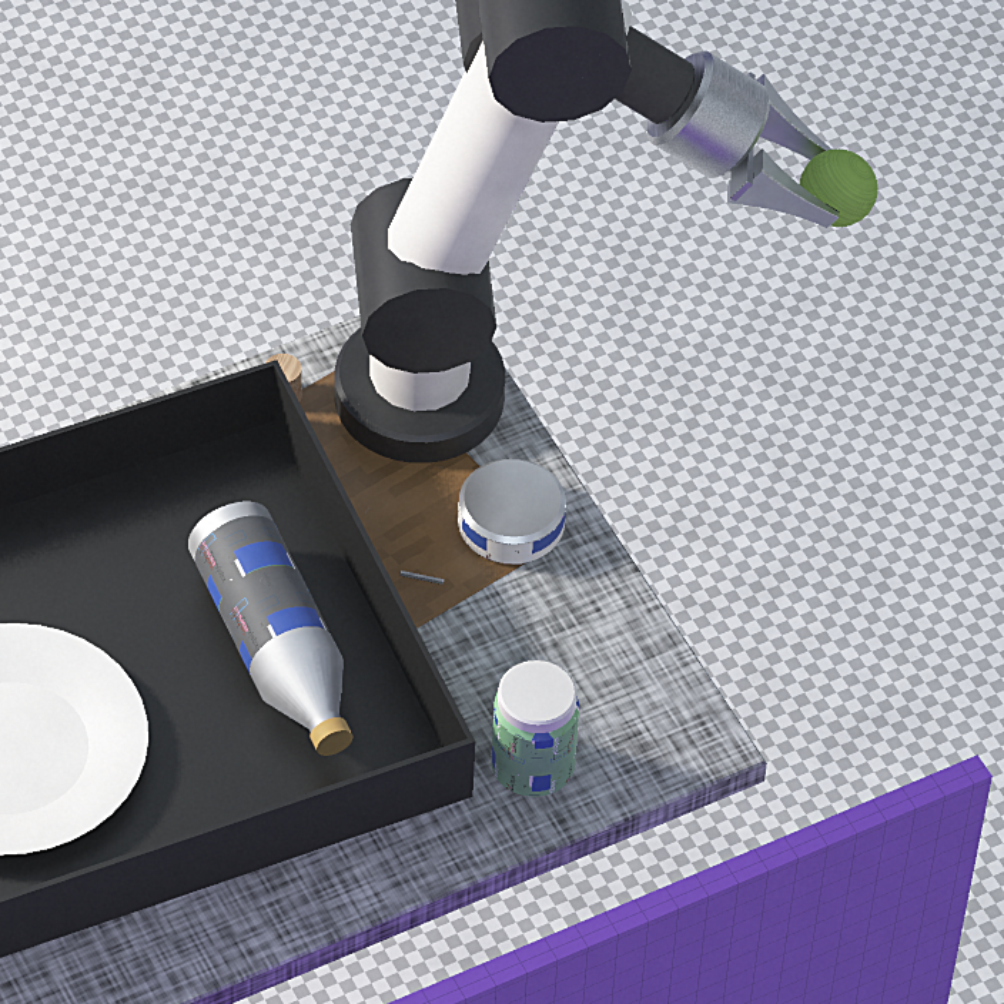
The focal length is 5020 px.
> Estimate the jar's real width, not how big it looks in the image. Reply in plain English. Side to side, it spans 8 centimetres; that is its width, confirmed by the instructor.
8 centimetres
